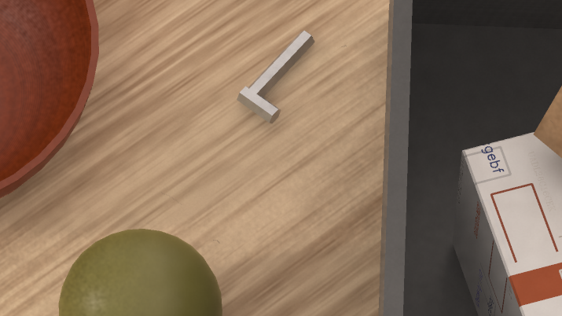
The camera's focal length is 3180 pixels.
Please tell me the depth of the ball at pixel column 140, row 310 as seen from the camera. approx. 1.186 m
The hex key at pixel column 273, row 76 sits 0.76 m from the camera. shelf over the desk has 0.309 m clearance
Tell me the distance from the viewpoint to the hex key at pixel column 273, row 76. 0.76 m
